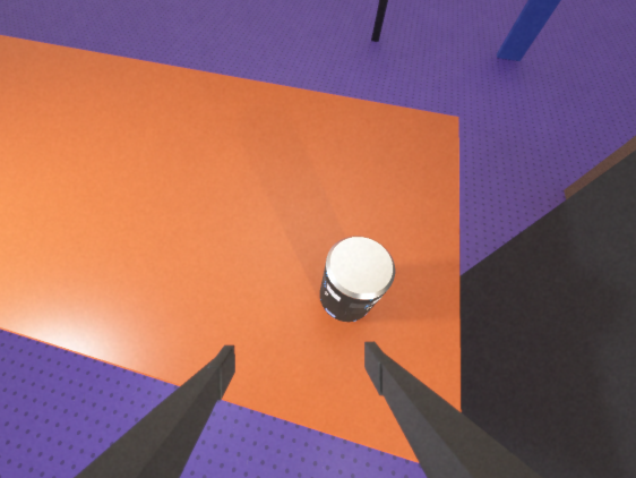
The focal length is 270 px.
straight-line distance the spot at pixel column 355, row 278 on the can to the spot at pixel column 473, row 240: 134 cm
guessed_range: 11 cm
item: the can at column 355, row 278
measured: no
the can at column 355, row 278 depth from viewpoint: 28 cm
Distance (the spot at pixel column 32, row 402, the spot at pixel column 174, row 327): 115 cm
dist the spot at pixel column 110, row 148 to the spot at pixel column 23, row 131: 19 cm
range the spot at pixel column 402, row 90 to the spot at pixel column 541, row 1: 105 cm
